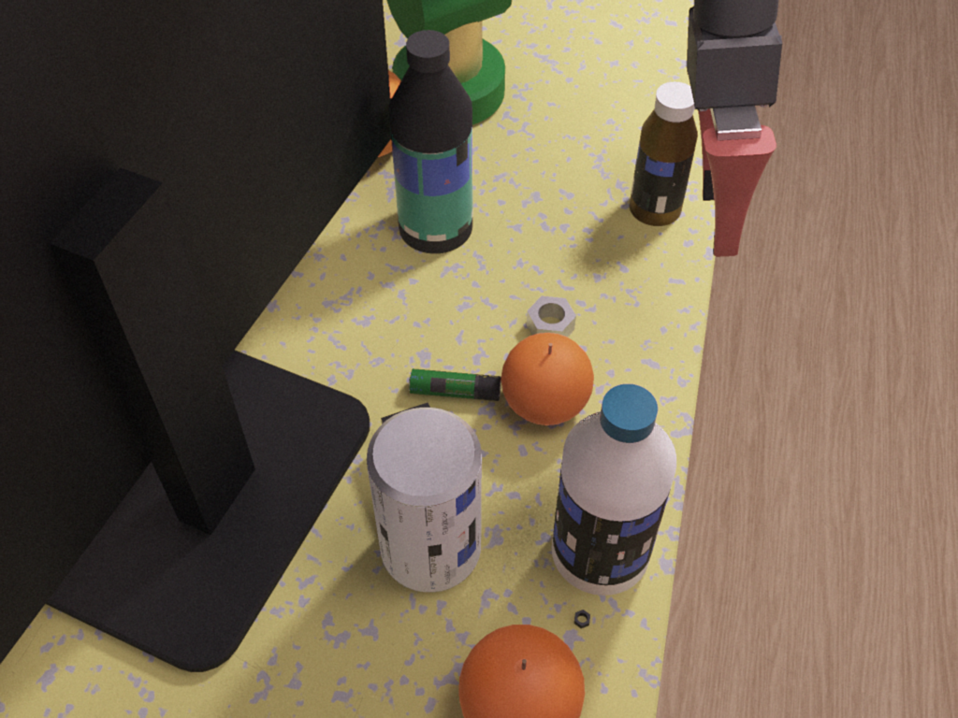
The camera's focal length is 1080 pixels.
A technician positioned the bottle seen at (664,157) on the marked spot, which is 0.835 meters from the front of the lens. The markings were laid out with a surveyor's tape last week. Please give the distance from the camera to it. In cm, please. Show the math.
Depth ≈ 83.5 cm (from the question)
Answer: 83.5 cm
